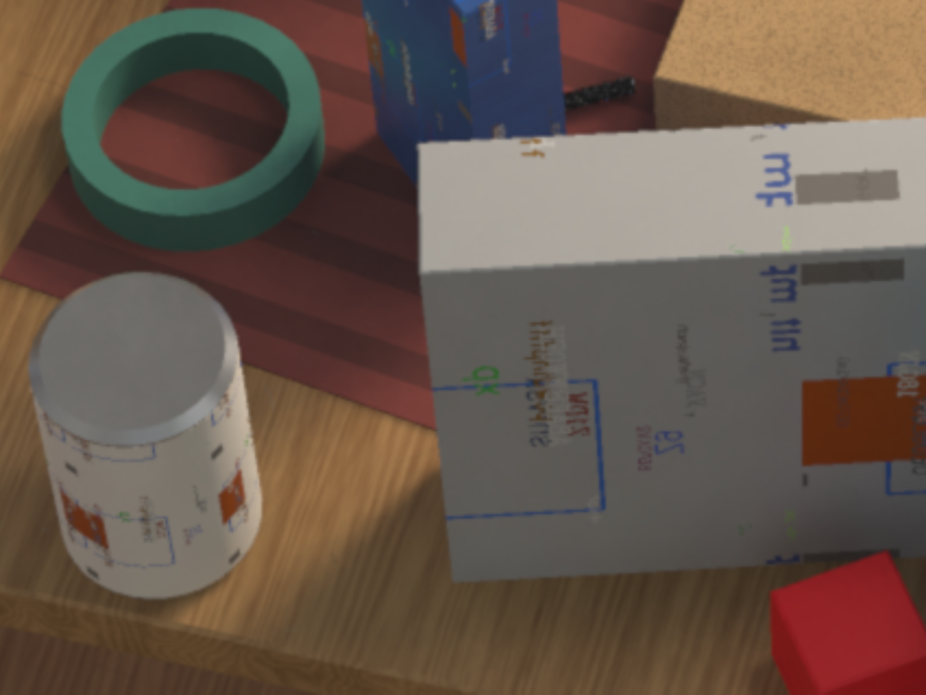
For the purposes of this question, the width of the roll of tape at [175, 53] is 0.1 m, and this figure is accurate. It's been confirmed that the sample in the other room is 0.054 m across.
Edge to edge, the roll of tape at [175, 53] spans 0.1 m.
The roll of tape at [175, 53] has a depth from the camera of 2.11 m.
